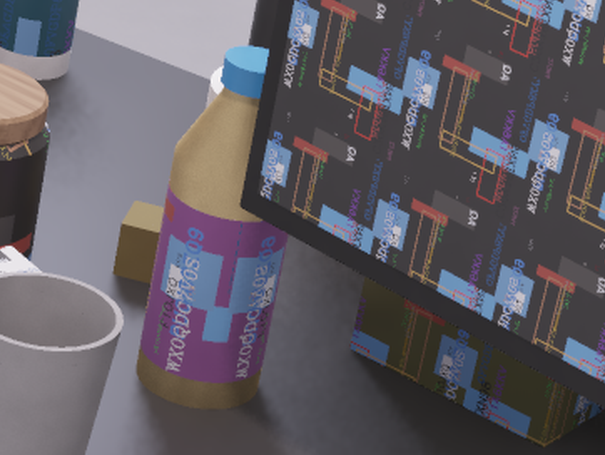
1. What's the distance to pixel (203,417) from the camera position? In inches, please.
54.4 in.
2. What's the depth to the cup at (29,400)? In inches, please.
47.8 in.
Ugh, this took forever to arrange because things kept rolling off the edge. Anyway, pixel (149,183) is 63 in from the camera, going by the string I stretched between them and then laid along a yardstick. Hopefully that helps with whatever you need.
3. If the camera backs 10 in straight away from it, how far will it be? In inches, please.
73 in.
